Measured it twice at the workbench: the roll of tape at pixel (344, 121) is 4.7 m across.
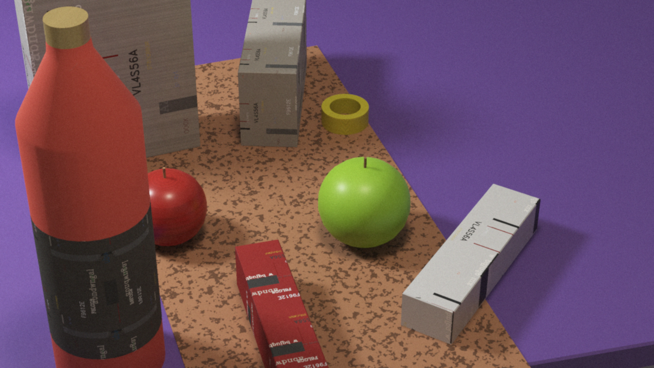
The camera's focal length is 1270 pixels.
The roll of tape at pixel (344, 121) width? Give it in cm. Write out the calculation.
4.7 m can't be right, so I'll go by the picture.
Depth: about 128.8 cm
Edges: (321, 114), (368, 114)
Span in pixels = 368 - 321 = 47 px
Physical span = depth * span in pixels / focal length = 128.8 * 47 / 1270 = 4.8 cm
